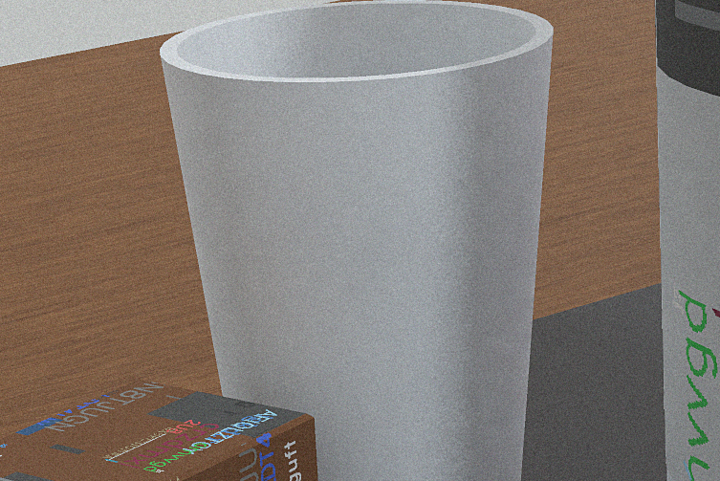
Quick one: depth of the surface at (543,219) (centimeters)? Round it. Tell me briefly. Roughly 401cm from the viewpoint.
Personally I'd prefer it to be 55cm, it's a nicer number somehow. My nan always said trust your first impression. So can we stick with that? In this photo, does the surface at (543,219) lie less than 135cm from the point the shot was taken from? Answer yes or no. no
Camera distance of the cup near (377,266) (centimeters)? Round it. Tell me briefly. Estimated at 46cm.
